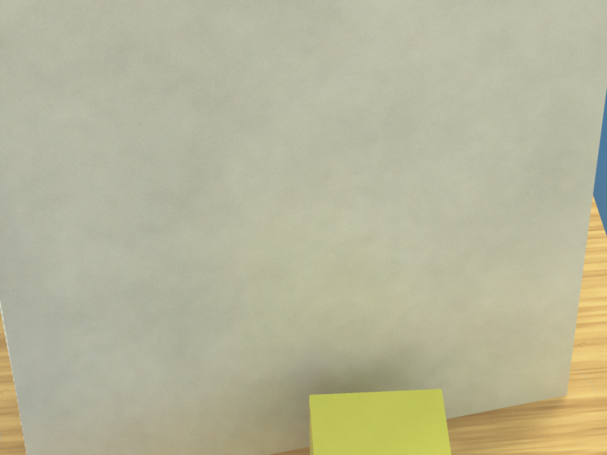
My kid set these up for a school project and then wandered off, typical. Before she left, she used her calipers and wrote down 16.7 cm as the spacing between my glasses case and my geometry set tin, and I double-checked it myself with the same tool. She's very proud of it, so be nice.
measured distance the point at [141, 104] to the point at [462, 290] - 18.6 cm.
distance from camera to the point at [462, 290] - 79.8 cm.
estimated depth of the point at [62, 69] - 66.7 cm.
